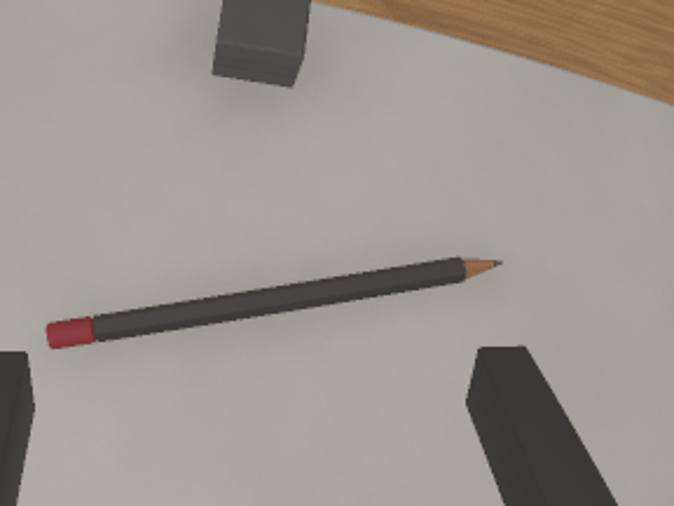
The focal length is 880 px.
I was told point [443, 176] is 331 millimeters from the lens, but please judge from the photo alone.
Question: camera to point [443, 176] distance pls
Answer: 288 millimeters

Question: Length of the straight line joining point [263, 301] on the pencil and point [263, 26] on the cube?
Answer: 82 millimeters

